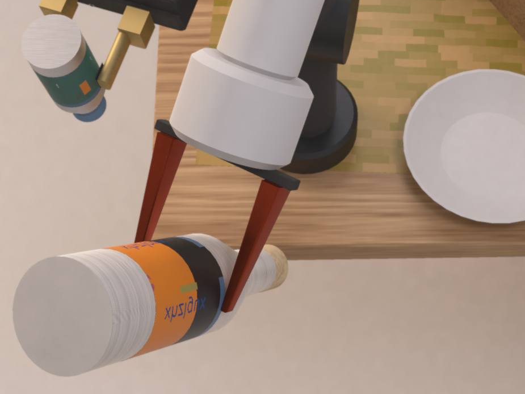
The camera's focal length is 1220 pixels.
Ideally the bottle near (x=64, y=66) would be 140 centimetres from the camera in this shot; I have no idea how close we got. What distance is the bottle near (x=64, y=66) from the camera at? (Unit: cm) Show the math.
Physical span ≈ 4.5 cm
Edge pixels: (42, 84), (92, 53)
Apparent span = √((92 - 42)² + (84 - 53)²) = 59 px
Distance = focal length × physical span / apparent span = 1220 × 4.5 / 59 = 93.1 cm
